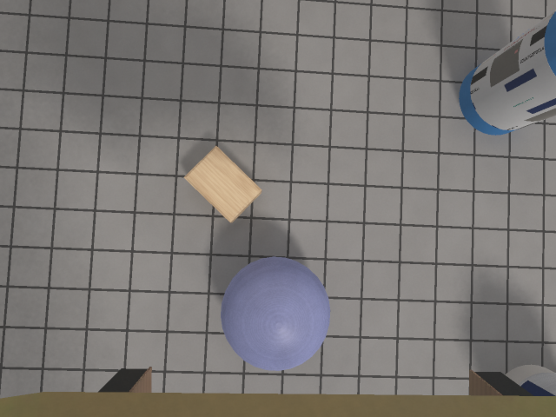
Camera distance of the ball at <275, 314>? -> 7.8 inches
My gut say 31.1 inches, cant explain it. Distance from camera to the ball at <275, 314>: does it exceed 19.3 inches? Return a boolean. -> False
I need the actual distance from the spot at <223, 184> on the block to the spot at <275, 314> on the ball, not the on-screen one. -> 3.6 inches
